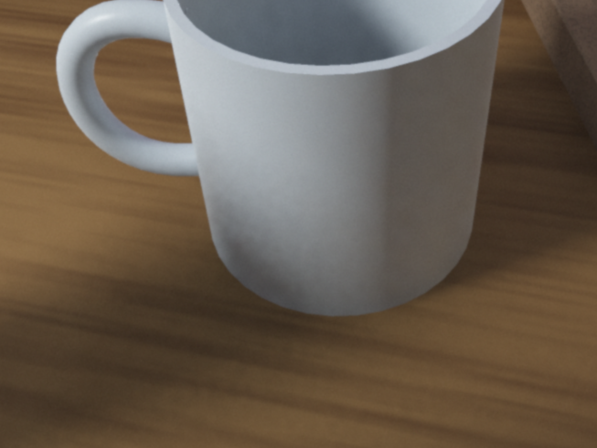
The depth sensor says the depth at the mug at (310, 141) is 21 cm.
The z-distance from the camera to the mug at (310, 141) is 21 cm.
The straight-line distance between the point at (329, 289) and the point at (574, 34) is 14.6 cm.
